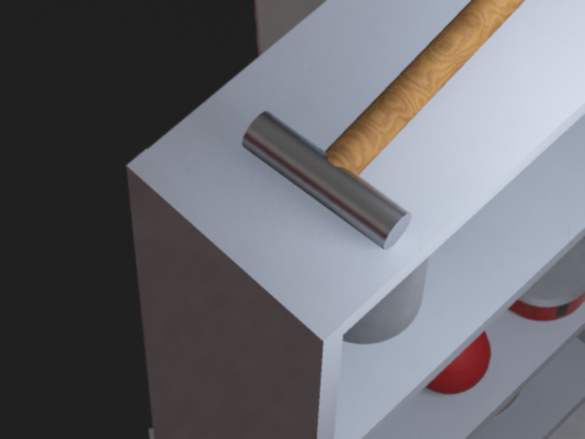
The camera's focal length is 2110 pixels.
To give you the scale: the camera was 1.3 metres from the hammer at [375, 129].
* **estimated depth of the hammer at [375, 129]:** 1.3 metres
